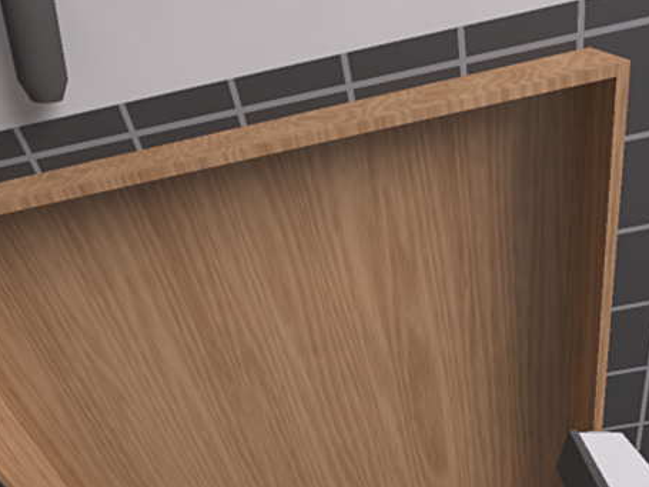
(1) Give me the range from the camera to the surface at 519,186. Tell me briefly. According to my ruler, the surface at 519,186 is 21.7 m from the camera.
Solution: Roughly 21.7 cm. The 21.7 m figure must have the wrong number or unit.
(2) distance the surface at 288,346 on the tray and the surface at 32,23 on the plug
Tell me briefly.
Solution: 16.1 cm
